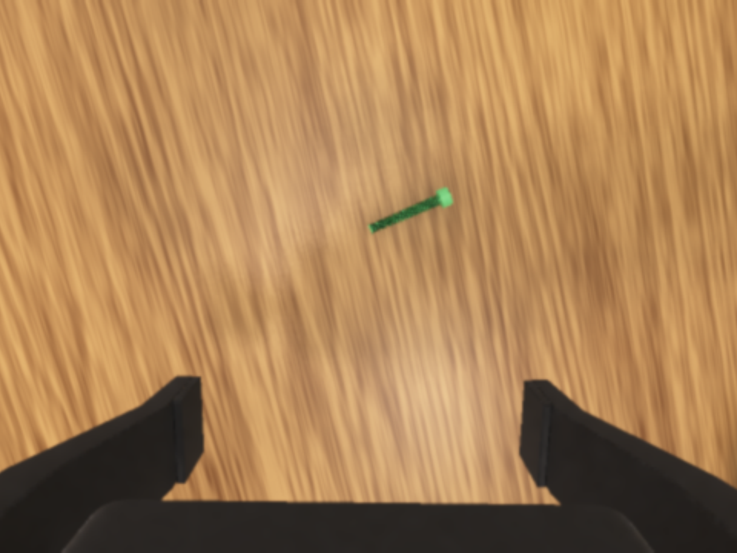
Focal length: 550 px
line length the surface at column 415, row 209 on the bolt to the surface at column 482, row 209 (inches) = 1.2
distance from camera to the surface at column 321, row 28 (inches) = 8.6
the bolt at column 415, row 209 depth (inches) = 8.8
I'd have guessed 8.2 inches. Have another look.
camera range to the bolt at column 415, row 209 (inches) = 8.8
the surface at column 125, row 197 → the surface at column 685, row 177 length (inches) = 9.2
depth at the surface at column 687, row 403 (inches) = 9.7
